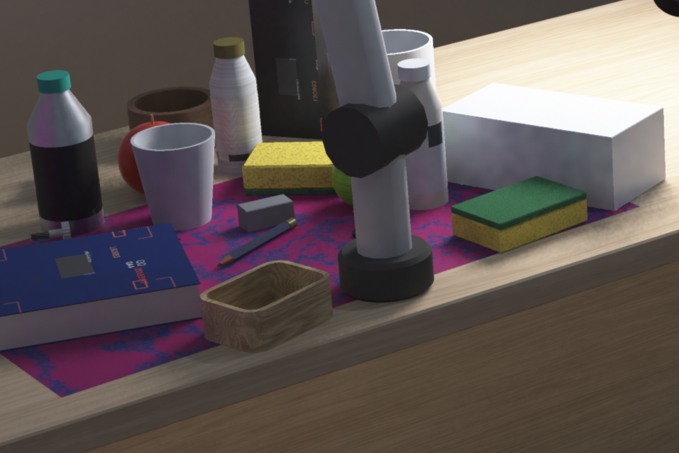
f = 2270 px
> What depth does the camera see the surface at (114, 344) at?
1.88 m.
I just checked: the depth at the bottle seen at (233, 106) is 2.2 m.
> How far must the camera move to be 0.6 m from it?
1.6 m.
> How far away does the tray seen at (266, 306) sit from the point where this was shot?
1.82 m.
